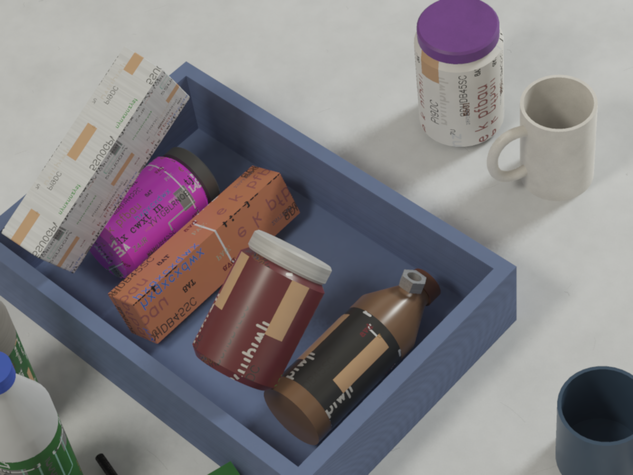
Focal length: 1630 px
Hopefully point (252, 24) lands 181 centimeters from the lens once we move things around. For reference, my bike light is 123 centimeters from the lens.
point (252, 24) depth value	161 centimeters
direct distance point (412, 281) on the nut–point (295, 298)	13 centimeters
